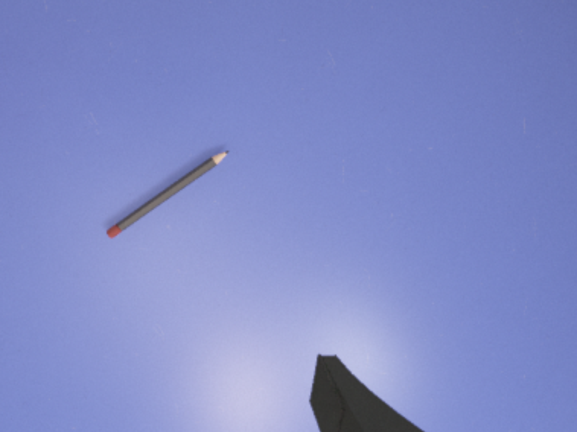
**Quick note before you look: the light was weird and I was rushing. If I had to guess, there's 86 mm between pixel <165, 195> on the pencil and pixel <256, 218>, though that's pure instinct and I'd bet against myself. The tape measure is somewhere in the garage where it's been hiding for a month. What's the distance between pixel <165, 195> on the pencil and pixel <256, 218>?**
72 mm

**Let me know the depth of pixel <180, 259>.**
376 mm

